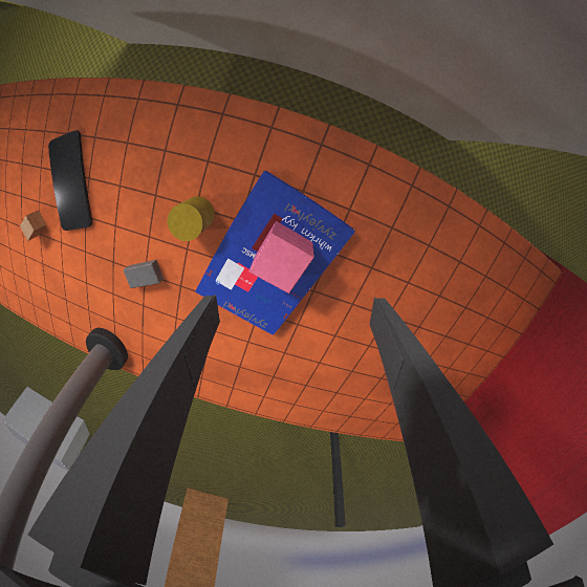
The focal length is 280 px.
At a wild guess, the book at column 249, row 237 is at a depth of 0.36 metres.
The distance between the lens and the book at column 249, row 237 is 0.32 metres.
